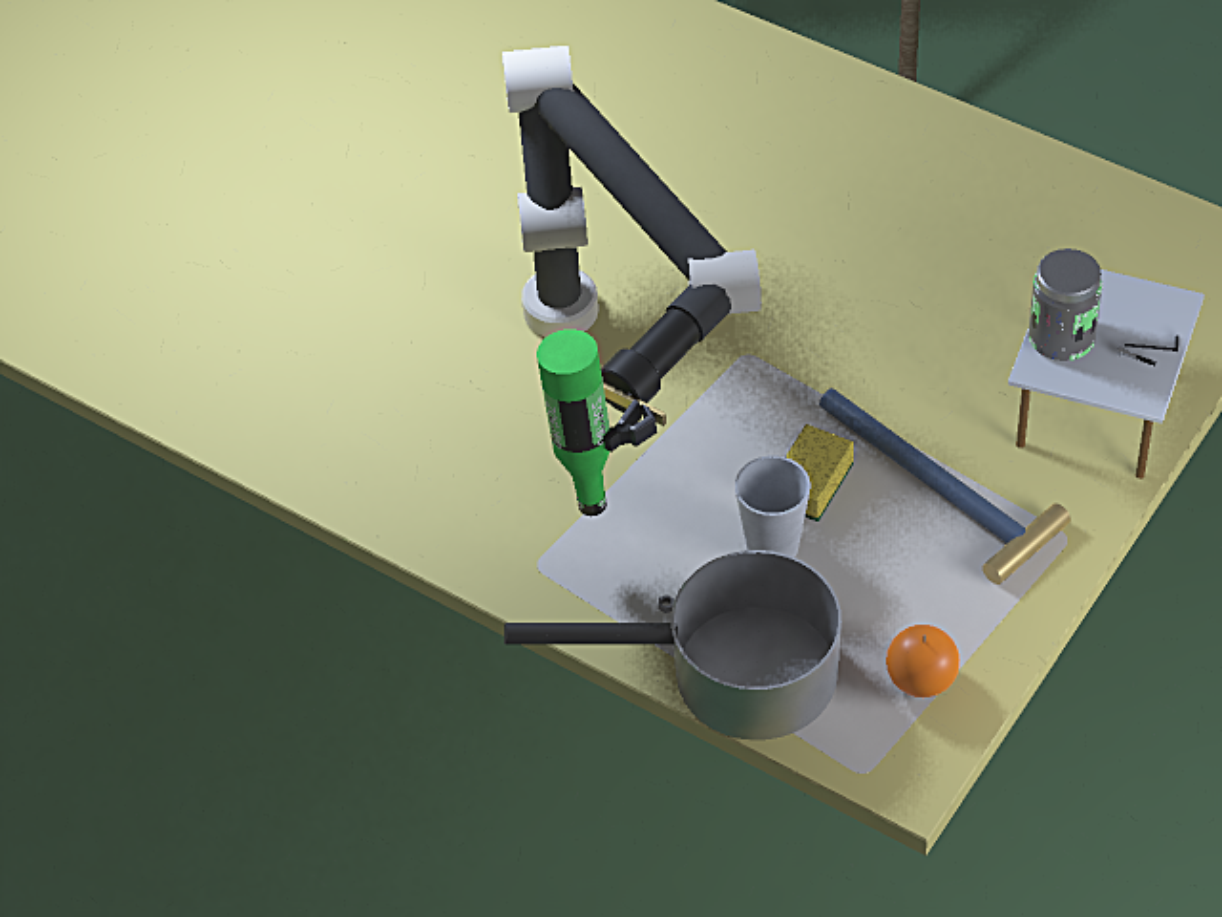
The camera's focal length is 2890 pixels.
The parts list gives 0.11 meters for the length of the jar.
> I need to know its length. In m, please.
0.11 meters
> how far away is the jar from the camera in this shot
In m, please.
2.71 meters
